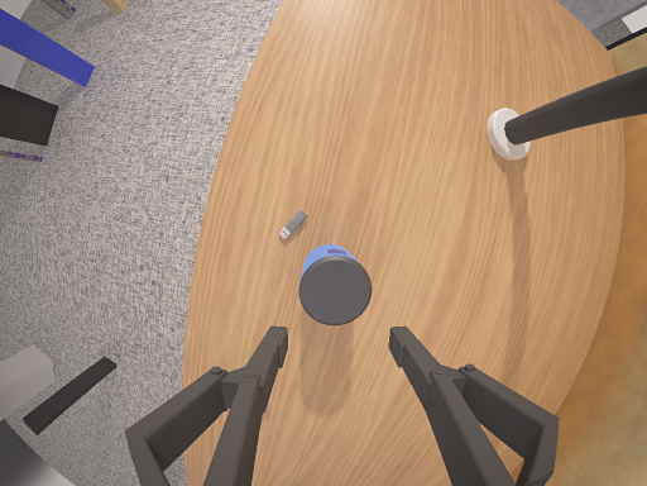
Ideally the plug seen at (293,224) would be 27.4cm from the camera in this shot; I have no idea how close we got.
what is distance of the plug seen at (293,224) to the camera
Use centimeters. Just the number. 35
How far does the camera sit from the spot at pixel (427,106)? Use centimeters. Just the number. 34.7
